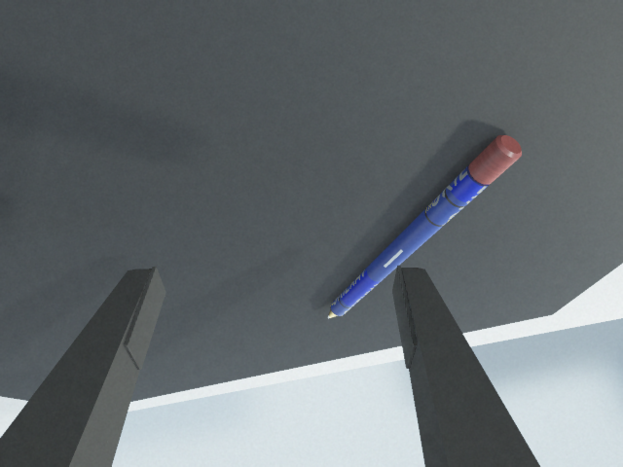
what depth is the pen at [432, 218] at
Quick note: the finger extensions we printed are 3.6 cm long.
Around 15.1 cm.
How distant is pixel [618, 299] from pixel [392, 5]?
Around 38.5 cm.
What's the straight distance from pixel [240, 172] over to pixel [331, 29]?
Around 4.9 cm.
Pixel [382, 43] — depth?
Around 9.1 cm.
